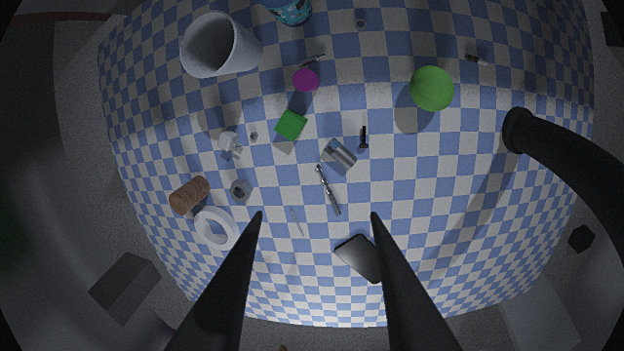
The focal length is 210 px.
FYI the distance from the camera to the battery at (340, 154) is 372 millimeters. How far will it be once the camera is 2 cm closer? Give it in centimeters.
35.2
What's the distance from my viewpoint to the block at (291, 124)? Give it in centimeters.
35.4
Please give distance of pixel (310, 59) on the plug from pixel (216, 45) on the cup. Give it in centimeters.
17.4
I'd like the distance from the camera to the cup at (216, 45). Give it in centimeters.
30.2
